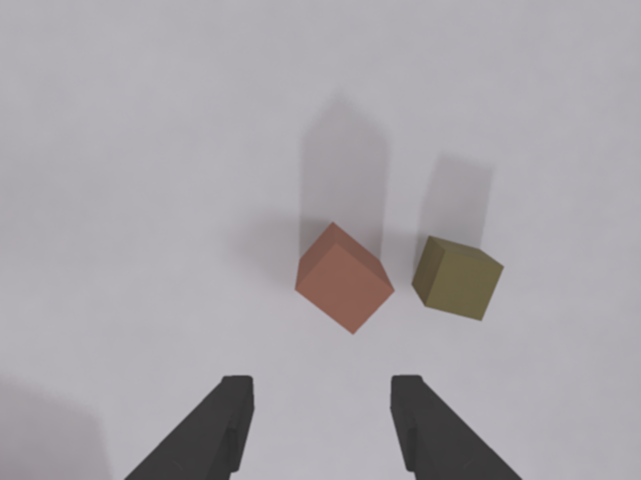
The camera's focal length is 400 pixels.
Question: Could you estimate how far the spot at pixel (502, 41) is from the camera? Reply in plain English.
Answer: Roughly 18.3 cm from the viewpoint.

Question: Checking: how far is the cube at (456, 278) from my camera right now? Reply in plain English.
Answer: The cube at (456, 278) sits about 18.2 cm away.

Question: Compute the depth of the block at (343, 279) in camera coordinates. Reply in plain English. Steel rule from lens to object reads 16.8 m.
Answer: I think there's been a mix-up: it looks like 16.8 cm, not 16.8 m.

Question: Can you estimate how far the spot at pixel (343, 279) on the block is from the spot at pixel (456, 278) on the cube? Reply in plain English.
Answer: About 5.5 cm, straight-line.

